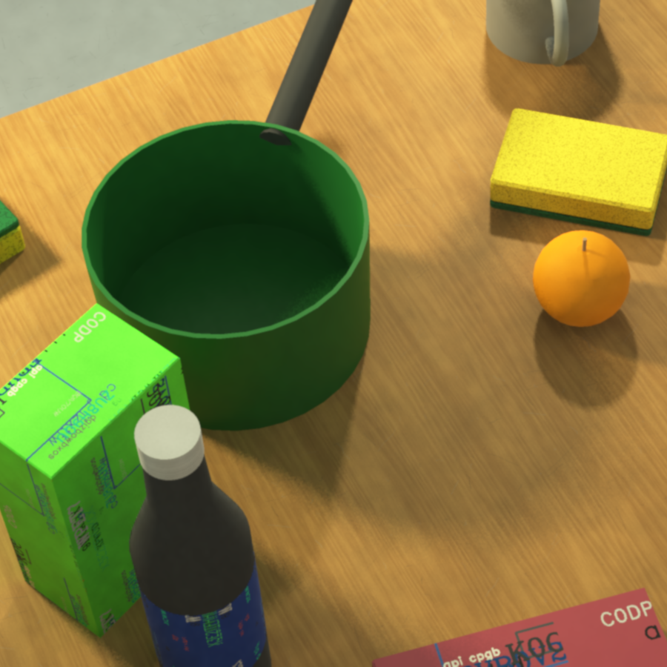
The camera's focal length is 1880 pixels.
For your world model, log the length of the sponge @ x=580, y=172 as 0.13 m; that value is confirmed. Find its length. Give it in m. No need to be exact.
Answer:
0.13 m
